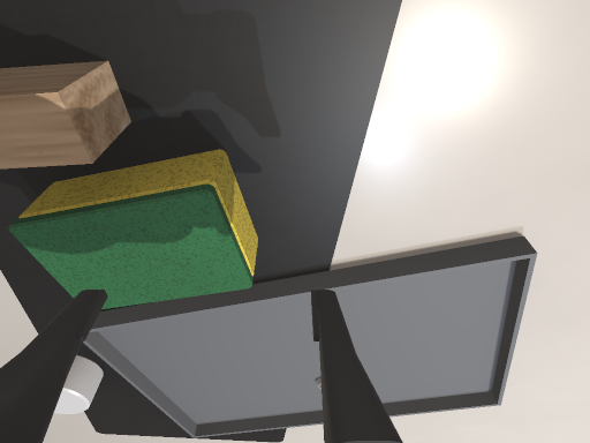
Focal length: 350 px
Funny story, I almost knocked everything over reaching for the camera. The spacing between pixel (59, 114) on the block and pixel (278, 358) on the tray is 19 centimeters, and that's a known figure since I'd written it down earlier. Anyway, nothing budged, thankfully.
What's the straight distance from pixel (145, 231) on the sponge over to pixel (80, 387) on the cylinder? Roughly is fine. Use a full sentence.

A straight line from pixel (145, 231) on the sponge to pixel (80, 387) on the cylinder would be 17 centimeters long.

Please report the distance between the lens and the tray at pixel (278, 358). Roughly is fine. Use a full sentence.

The camera depth at the tray at pixel (278, 358) is 23 centimeters.

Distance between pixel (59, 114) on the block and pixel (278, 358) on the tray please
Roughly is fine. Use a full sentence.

Going straight from pixel (59, 114) on the block to pixel (278, 358) on the tray covers 19 centimeters.

